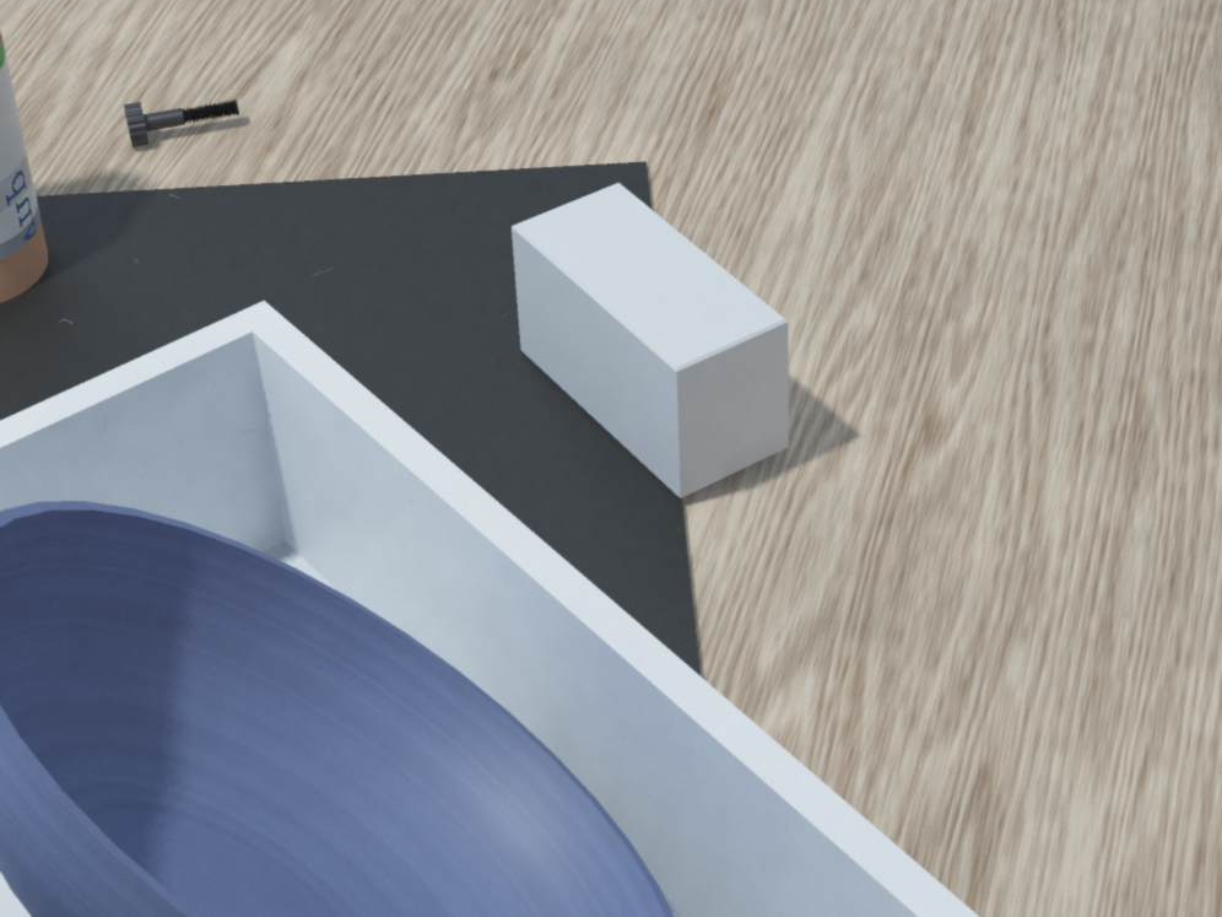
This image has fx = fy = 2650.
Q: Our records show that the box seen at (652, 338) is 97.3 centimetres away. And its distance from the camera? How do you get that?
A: Depth ≈ 97.3 cm (your figure)
Answer: 97.3 cm
